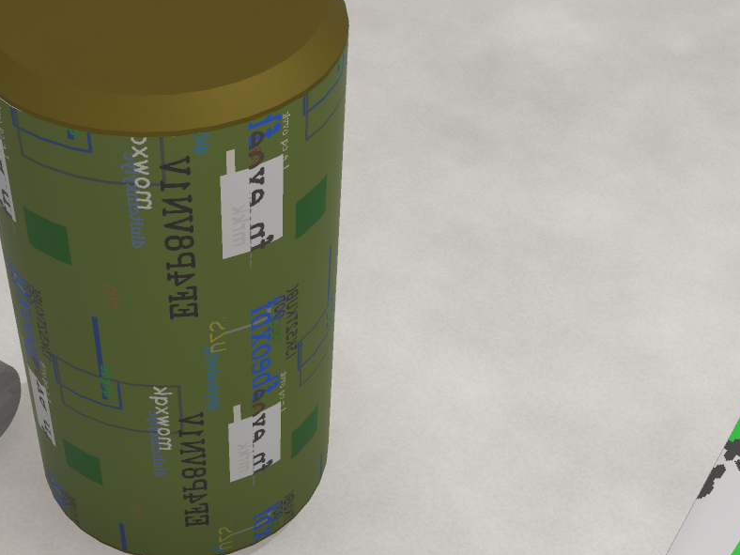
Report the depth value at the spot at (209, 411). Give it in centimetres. 24.6
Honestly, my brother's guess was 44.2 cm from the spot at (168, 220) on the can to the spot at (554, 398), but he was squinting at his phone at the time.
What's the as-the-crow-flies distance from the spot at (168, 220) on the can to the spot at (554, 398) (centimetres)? 14.2
